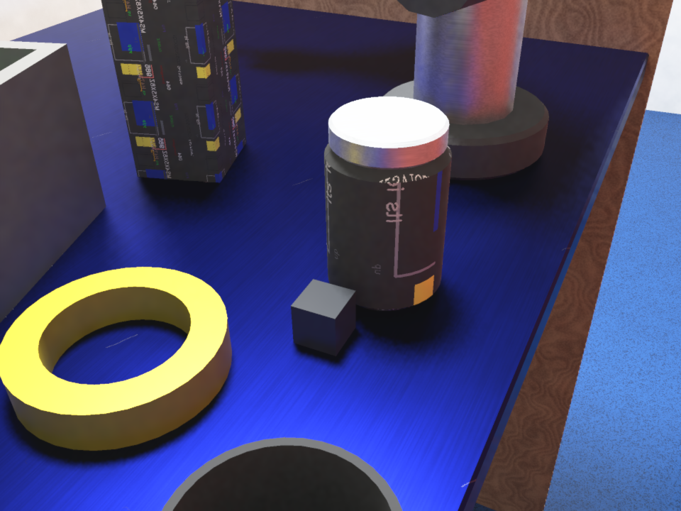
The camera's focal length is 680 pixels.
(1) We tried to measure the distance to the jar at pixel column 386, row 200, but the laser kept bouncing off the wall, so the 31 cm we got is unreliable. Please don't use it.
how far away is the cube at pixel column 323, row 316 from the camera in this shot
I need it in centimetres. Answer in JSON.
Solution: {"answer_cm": 35.6}
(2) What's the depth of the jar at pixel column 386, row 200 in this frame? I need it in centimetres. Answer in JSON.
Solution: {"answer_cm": 35}
